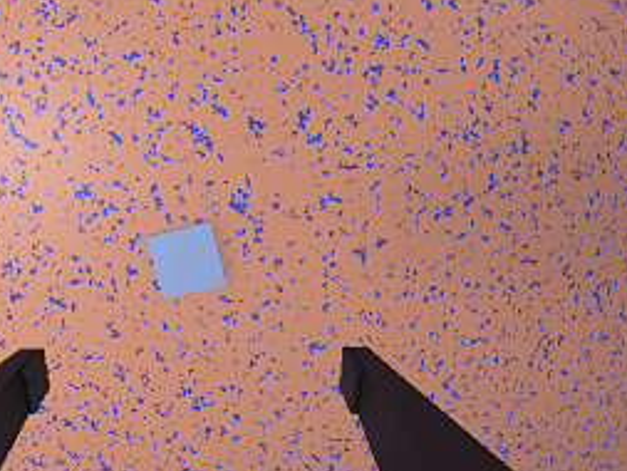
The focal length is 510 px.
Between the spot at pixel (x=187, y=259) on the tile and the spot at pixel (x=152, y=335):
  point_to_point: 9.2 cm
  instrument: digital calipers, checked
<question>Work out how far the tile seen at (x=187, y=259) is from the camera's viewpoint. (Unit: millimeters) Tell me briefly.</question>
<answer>Depth: 457 mm.</answer>
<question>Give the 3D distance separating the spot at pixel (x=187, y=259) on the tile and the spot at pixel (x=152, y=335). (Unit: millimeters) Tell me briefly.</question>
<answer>Based on your figure, 92 mm.</answer>
